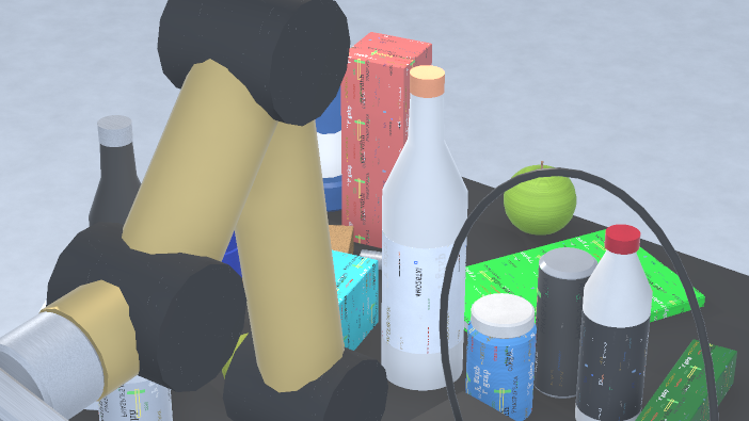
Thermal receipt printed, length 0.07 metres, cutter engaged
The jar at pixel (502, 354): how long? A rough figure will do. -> 0.1 metres
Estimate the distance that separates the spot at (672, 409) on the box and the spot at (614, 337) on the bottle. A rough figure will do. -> 0.1 metres
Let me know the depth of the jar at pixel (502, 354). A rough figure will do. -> 1.5 metres
